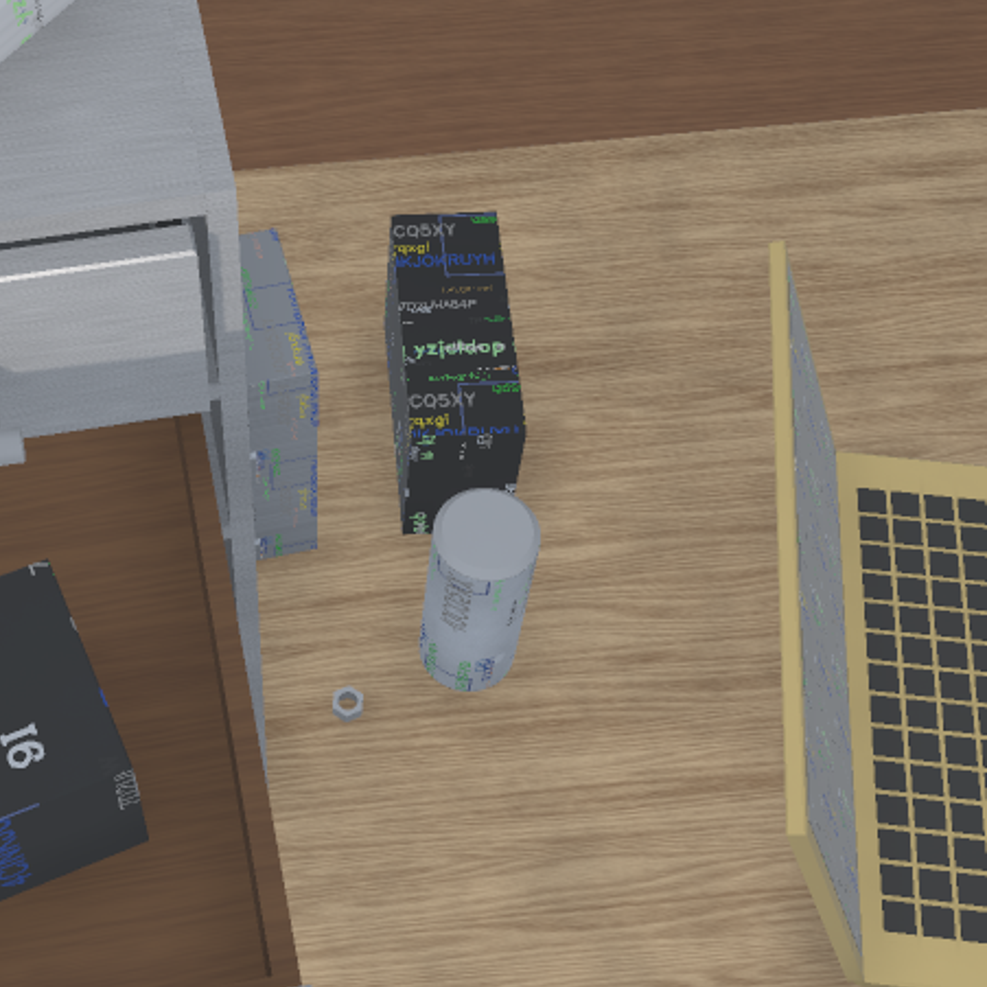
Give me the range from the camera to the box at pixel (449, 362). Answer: 36 in
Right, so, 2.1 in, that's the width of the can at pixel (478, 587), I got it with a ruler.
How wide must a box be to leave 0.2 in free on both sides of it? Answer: 2.5 in
